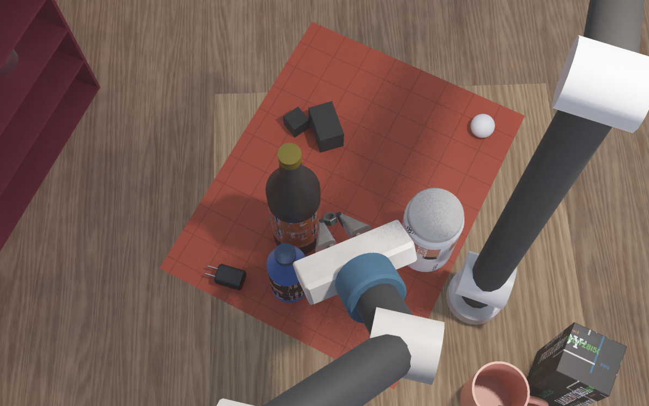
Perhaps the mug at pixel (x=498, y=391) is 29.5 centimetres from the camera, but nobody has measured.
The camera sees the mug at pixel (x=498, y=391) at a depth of 119.1 centimetres.
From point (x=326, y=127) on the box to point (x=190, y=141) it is 107.1 centimetres.
